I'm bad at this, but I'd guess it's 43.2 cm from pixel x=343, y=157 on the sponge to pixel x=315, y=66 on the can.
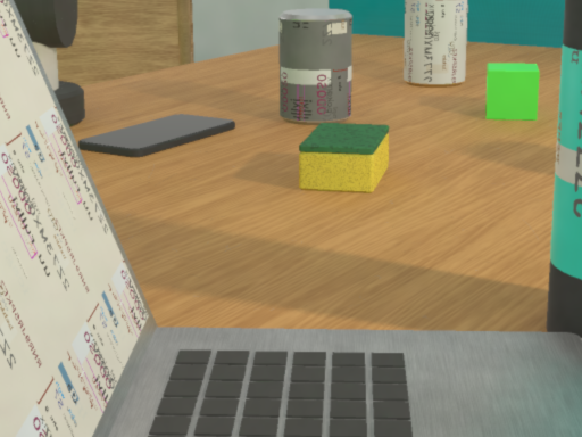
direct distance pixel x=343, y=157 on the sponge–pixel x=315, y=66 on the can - 26.8 cm
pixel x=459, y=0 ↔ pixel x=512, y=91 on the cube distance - 22 cm
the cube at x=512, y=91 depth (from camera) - 119.7 cm
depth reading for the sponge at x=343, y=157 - 92 cm
